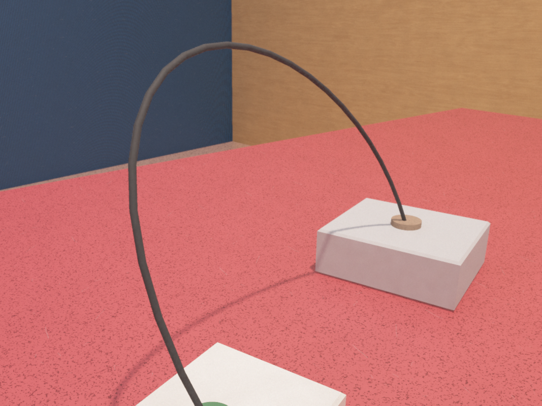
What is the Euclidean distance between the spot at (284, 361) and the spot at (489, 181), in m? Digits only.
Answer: 0.506
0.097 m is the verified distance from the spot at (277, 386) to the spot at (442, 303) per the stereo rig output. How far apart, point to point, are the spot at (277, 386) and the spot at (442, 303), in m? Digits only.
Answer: 0.097
